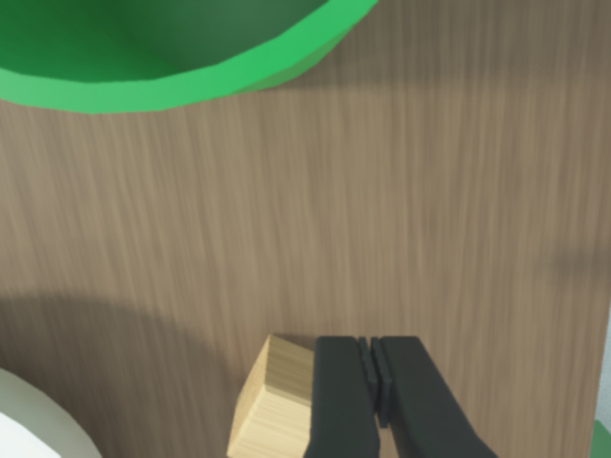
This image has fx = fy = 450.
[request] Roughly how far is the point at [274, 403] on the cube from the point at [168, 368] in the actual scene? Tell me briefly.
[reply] About 5.4 centimetres, straight-line.
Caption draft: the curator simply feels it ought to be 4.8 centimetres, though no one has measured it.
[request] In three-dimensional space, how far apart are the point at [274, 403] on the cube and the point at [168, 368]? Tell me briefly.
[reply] Around 5.4 centimetres.
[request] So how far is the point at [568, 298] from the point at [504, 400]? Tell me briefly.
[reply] 4.8 centimetres
